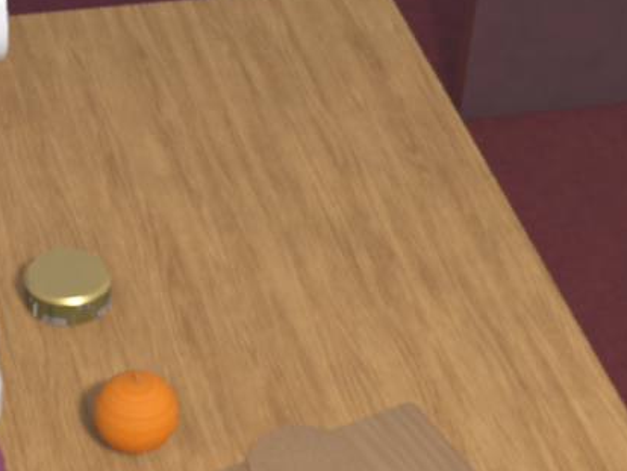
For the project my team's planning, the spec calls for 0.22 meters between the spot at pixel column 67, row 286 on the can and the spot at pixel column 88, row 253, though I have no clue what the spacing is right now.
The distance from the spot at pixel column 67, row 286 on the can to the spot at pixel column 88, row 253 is 0.05 meters.
